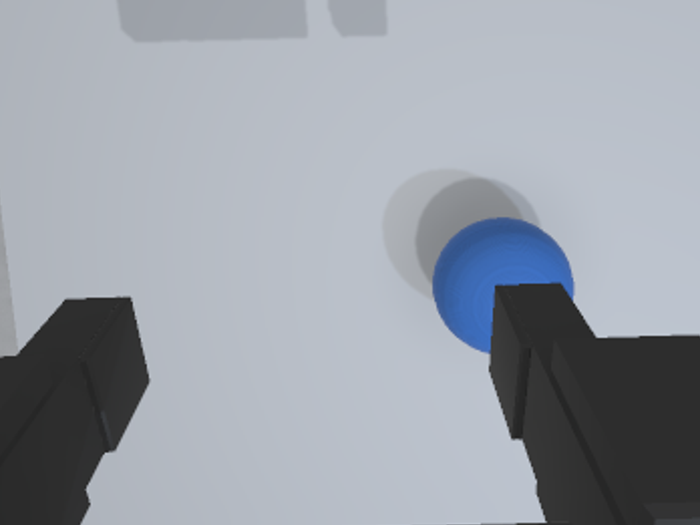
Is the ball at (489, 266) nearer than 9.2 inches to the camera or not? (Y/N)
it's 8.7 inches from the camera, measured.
Y.
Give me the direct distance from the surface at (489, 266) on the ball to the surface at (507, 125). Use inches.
Approximately 2.9 inches.
